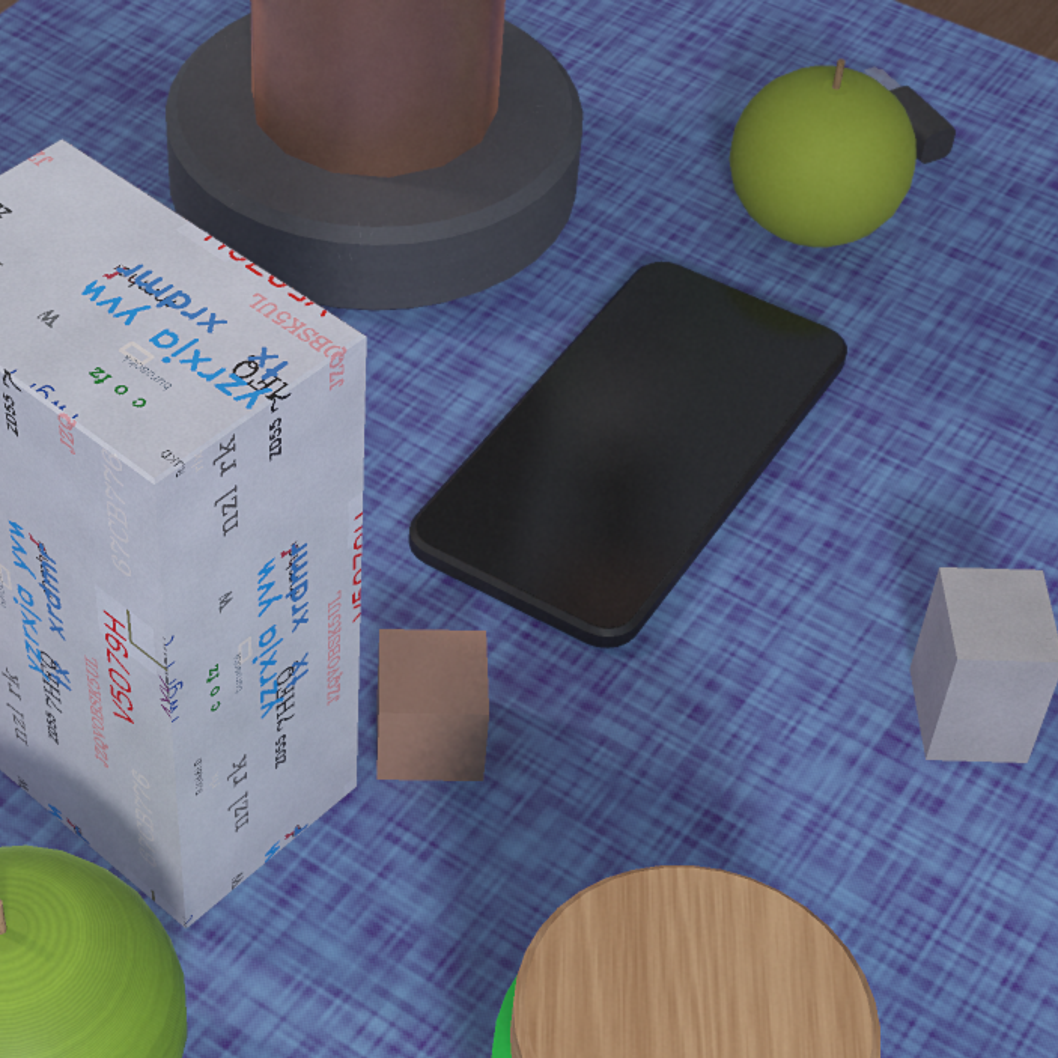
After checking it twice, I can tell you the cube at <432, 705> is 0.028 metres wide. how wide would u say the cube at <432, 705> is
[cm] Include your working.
True size ≈ 2.8 cm (from the question)
There's nothing to calculate: the width is 2.8 cm.
